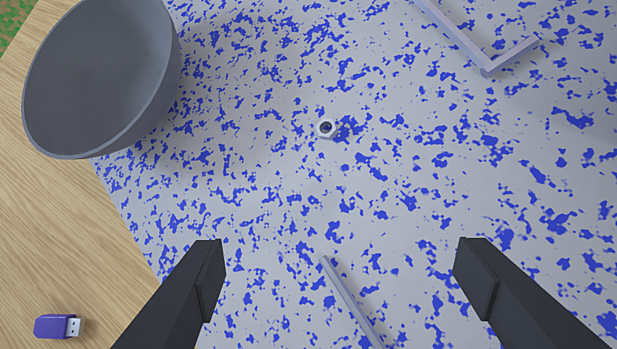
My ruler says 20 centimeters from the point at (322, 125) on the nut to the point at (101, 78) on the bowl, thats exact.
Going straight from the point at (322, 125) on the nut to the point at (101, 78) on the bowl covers 20 centimeters.
